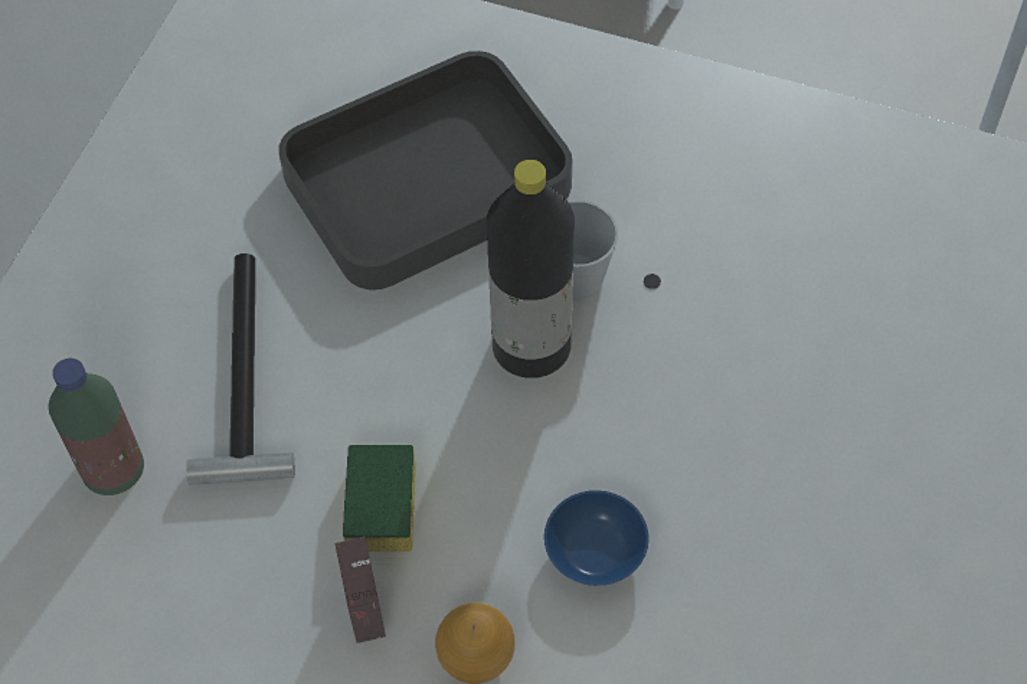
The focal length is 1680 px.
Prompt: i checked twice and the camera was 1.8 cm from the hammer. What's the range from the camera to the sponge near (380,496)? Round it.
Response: 1.7 m

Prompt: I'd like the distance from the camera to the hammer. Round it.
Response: 1.8 cm can't be right. It looks like about 1.8 m.

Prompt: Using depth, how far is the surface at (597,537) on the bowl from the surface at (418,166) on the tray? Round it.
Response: 0.5 m

